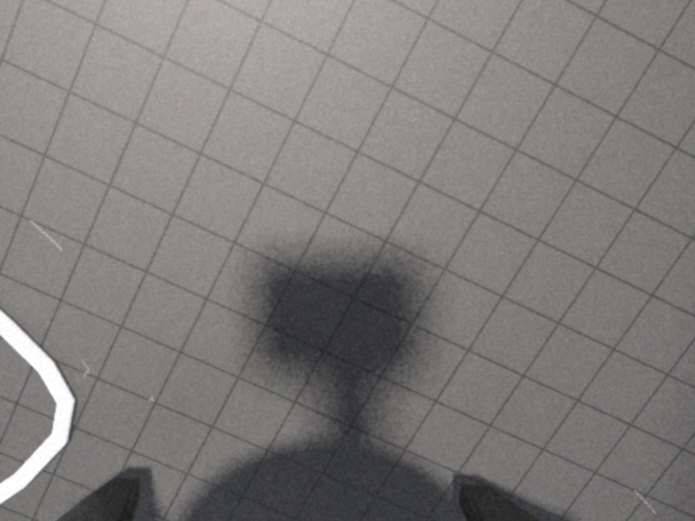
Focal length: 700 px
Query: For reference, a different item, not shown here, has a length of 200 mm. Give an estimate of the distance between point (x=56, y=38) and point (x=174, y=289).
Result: 65 mm
